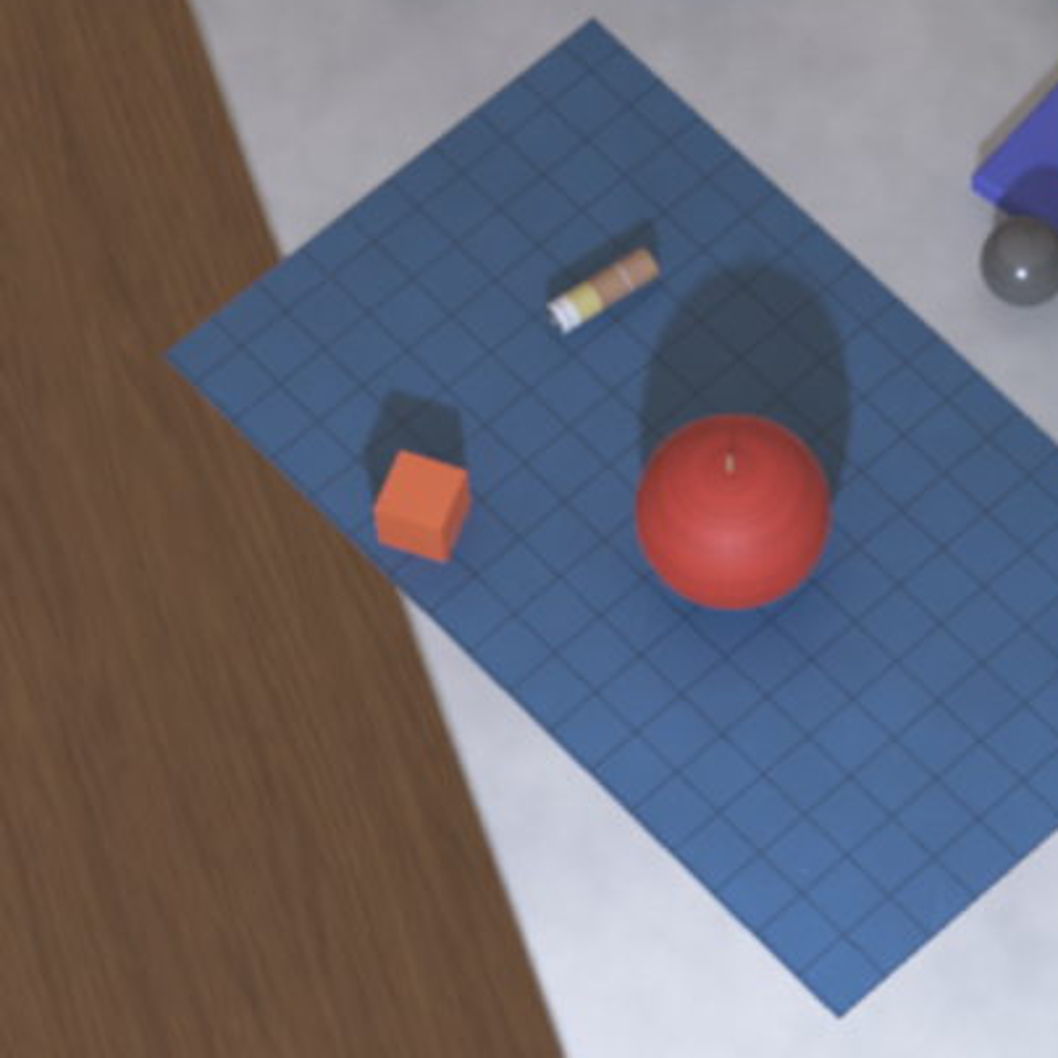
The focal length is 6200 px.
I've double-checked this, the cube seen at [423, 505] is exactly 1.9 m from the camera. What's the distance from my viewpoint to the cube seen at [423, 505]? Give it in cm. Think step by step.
Depth = 190.0 cm, as given
So the depth is 190.0 cm.
